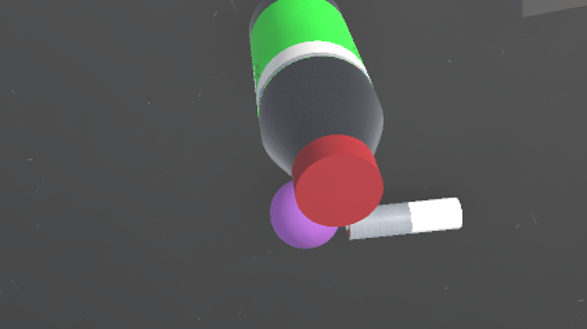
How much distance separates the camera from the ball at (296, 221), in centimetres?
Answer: 38.7
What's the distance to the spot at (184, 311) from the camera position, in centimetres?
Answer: 46.5
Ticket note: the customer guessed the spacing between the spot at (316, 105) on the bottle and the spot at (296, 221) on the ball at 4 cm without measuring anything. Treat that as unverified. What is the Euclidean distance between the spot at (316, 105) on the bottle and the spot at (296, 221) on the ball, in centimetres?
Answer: 13.8
